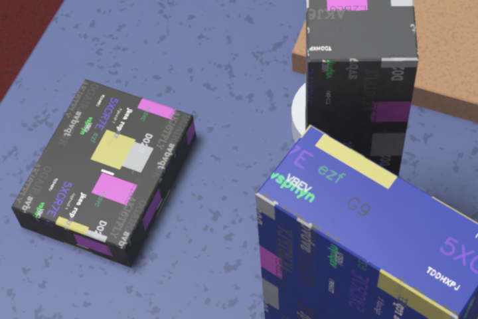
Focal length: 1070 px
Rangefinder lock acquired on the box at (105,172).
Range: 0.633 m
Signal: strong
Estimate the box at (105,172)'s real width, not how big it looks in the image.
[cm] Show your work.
Distance = 63.3 cm (given)
Opposite edges: (49, 142), (164, 200)
Apparent span = √((164 - 49)² + (200 - 142)²) = 129 px
Real span = distance · apparent span / focal length = 63.3 · 129 / 1070 = 7.6 cm
